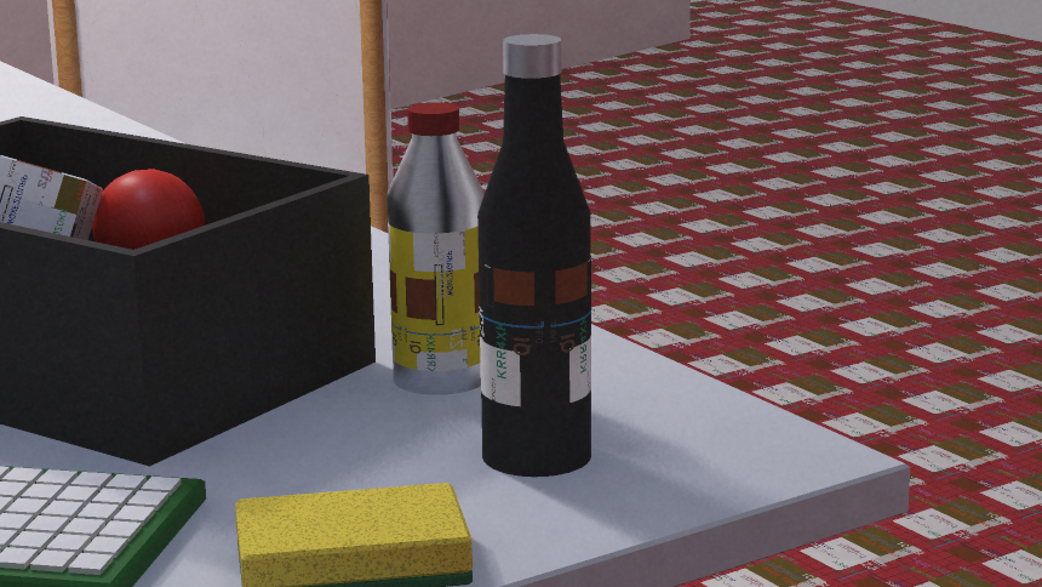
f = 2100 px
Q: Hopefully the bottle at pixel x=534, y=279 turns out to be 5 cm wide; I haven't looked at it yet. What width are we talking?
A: About 5.9 cm
